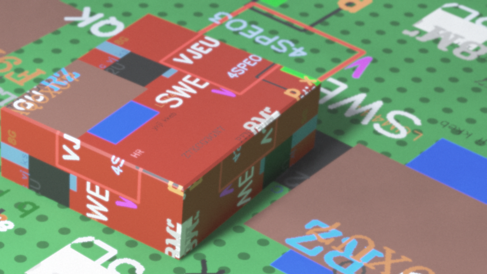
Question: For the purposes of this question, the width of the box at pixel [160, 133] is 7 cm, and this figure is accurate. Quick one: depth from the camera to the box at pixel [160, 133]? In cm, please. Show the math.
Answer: Actual size: about 7.0 cm (as stated)
Opposite edges: (50, 76), (272, 181)
Size in the image = sqrt((272 - 50)^2 + (181 - 76)^2) = 246 px
Focal length: about 1620 px
Distance from the camera = focal length * actual size / size in the image = 1620 * 7.0 / 246 = 46.1 cm
